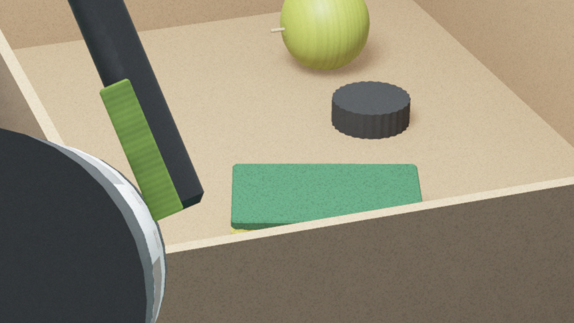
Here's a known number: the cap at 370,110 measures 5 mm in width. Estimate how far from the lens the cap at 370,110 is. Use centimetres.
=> approx. 121 cm
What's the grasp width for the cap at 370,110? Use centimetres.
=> That 5 mm doesn't fit this picture. I'd estimate 5 cm.
